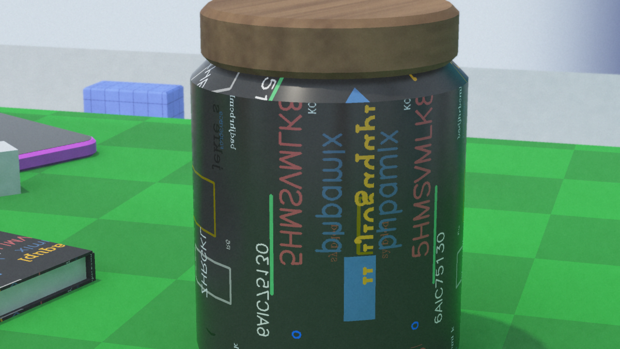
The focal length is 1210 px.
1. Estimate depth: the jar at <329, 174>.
That's 0.303 meters.
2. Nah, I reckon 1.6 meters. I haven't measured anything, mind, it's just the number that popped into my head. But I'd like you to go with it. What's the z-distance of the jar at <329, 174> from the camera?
Depth: 0.303 meters.
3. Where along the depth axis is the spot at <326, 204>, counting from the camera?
About 0.305 meters.
